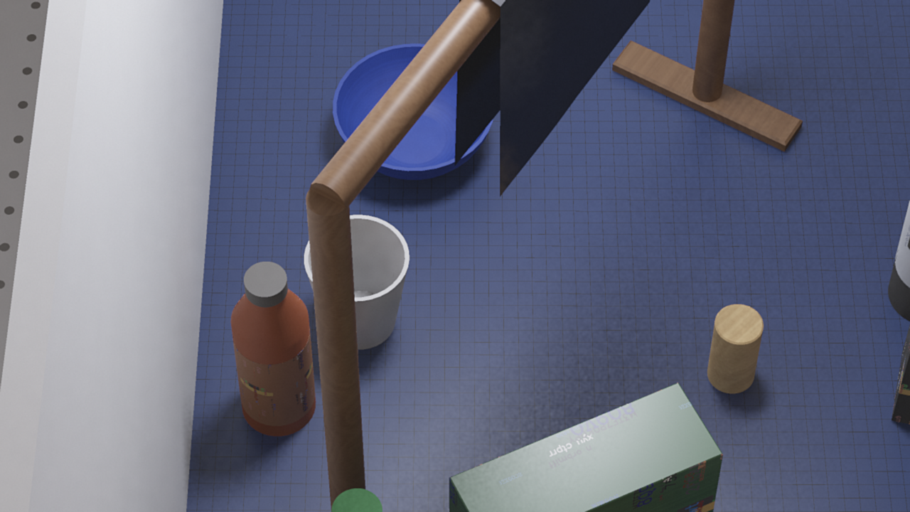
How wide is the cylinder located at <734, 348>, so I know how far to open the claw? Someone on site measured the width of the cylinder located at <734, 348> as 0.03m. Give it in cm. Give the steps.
Actual span ≈ 3.0 cm (given)
So the width is 3.0 cm.
